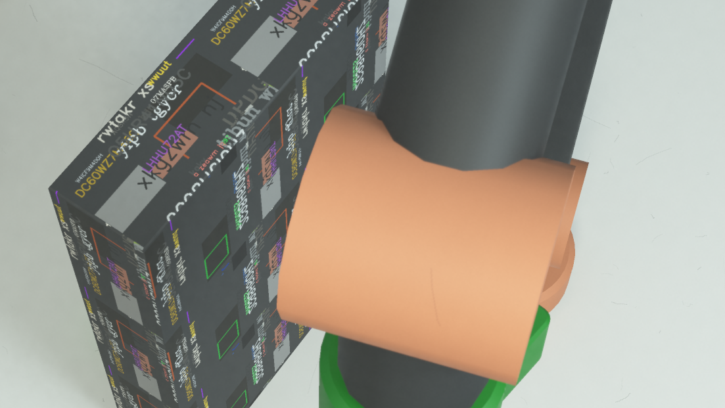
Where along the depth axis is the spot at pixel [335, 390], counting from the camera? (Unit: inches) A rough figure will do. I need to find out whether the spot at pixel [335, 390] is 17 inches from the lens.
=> 21 inches
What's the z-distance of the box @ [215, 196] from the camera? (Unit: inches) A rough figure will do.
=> 30 inches
